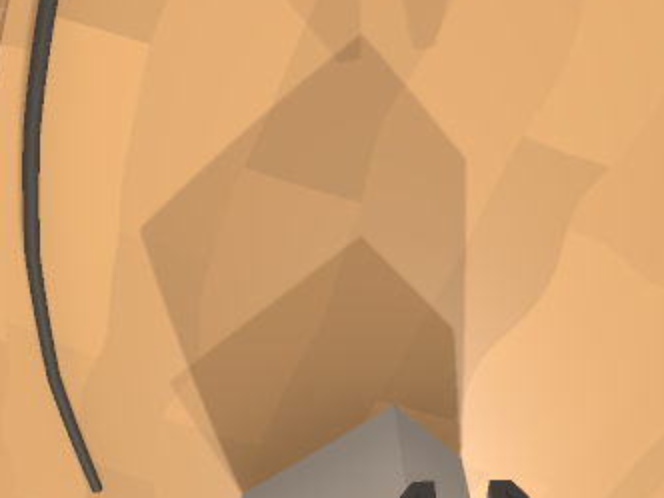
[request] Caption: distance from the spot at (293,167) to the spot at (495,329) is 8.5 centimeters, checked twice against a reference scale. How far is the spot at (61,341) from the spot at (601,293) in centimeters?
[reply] 18.1 centimeters
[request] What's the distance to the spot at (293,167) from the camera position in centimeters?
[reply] 16.6 centimeters
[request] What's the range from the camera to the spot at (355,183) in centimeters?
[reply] 16.8 centimeters
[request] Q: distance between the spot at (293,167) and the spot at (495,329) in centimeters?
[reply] 8.5 centimeters
